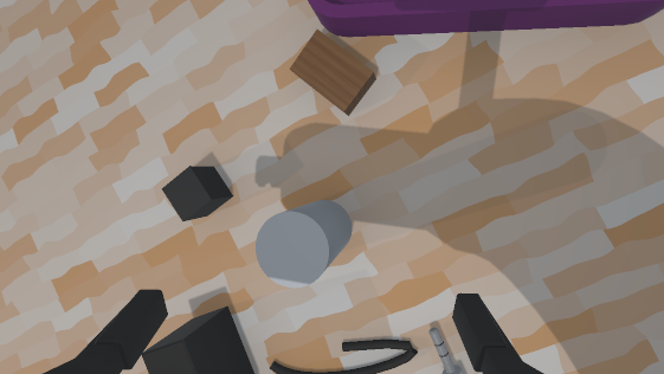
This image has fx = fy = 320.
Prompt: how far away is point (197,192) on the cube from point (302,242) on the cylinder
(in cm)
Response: 9.6

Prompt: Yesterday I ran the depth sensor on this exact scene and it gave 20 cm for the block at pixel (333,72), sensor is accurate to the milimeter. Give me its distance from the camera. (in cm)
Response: 20

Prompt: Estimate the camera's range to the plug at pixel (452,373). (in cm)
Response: 19.8

